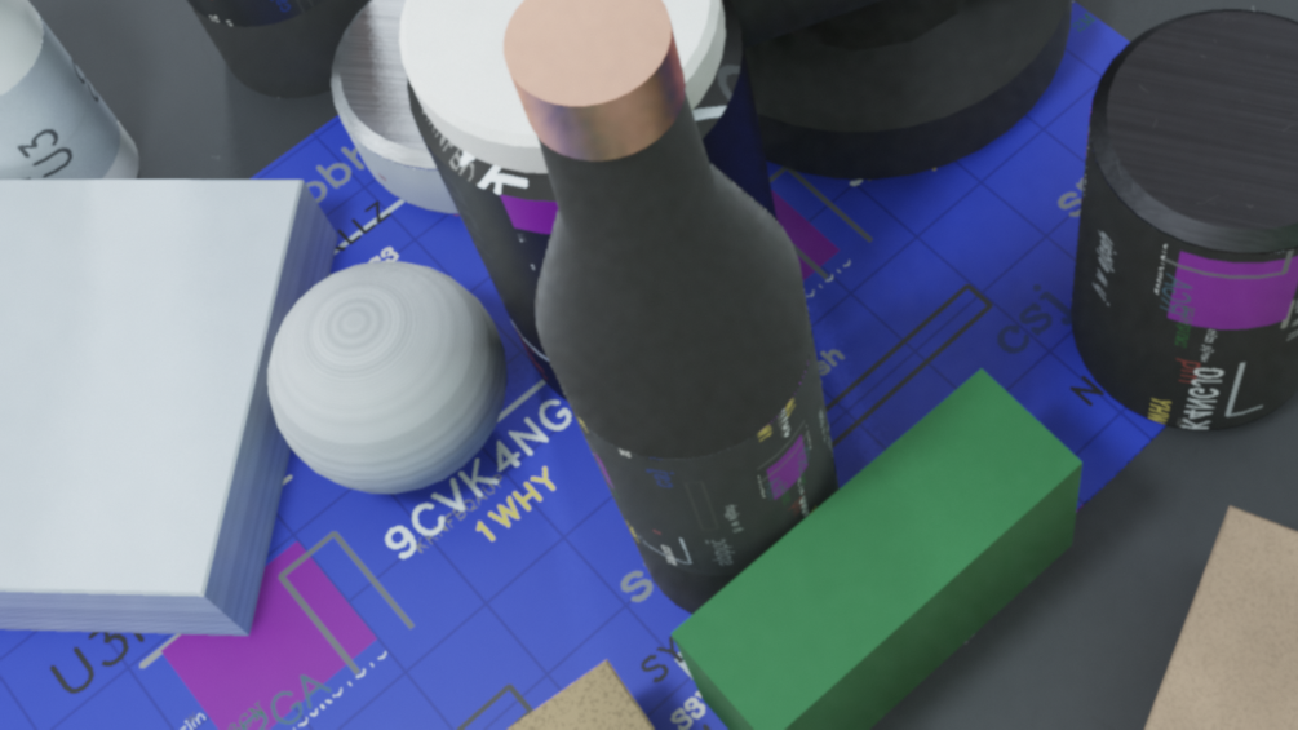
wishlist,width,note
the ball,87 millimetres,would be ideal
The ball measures 64 millimetres across.
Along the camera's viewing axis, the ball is 466 millimetres out.
